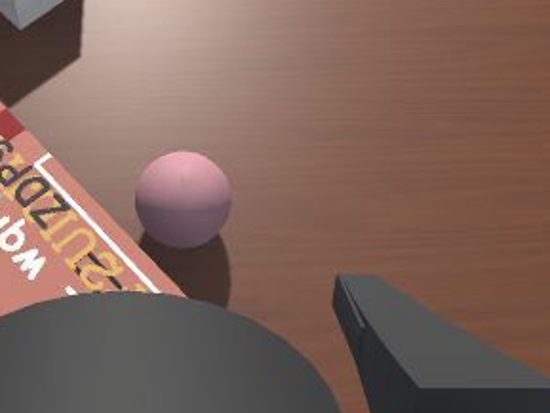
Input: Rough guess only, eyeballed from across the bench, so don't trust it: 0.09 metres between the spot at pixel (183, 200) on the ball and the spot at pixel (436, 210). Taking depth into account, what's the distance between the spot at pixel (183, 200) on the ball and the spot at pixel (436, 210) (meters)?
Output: roughly 0.13 metres
